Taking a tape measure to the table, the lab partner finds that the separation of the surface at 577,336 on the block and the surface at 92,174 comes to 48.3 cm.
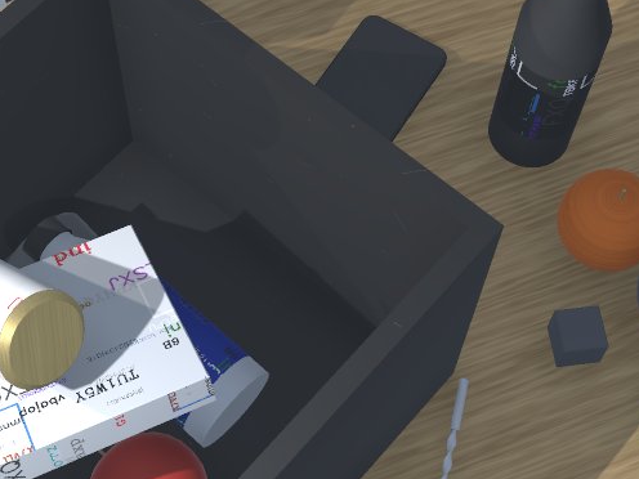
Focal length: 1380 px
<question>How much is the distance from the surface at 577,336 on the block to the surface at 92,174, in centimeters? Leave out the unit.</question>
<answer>48.3</answer>
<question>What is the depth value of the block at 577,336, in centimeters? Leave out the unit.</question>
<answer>123.7</answer>
